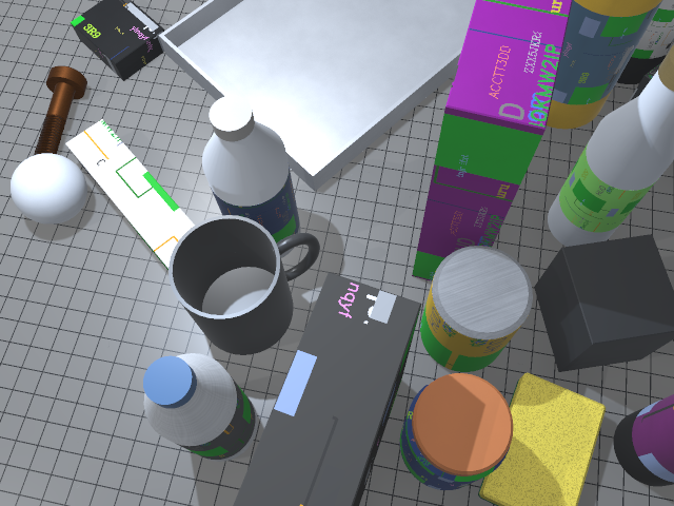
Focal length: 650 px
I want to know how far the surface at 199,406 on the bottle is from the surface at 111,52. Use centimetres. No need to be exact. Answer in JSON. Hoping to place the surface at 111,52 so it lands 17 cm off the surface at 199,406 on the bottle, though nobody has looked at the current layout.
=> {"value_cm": 43}
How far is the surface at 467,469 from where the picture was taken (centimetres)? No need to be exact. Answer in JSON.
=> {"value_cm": 42}
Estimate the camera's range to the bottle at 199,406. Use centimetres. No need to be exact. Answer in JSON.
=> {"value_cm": 41}
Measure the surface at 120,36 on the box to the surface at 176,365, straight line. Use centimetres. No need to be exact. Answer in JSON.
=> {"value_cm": 44}
